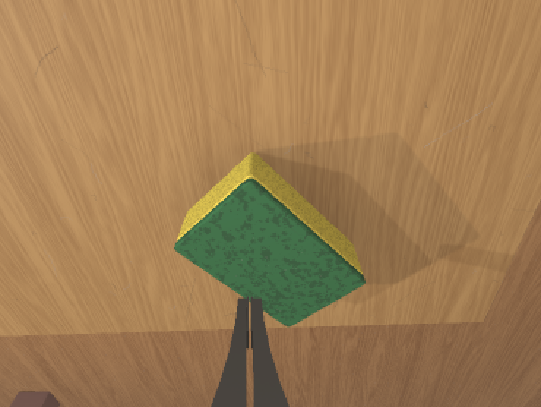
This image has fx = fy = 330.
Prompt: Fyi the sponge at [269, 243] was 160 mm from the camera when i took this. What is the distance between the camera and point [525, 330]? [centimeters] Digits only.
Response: 139.1

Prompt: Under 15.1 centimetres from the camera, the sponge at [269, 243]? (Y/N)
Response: N

